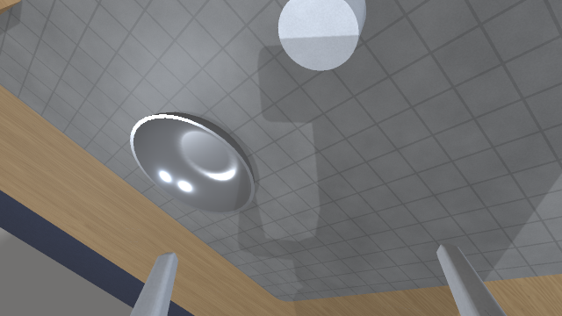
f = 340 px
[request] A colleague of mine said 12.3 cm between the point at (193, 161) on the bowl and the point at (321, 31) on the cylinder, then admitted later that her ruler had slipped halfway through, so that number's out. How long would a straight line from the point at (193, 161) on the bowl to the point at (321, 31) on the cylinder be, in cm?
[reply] 19.7 cm
